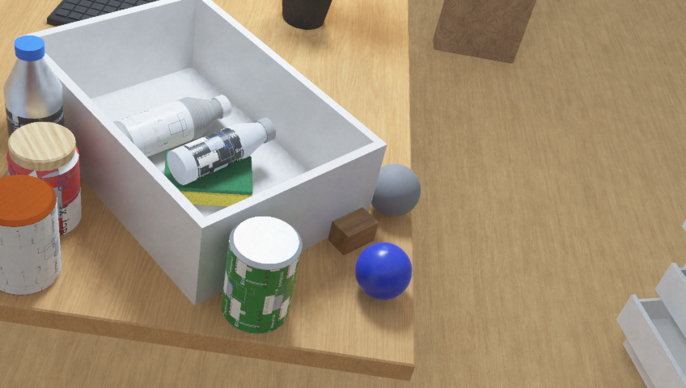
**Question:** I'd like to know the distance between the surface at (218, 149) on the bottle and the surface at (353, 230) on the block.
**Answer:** 7.3 inches

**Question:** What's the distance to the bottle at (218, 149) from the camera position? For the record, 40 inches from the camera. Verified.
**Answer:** 40 inches

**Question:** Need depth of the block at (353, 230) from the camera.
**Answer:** 39.8 inches

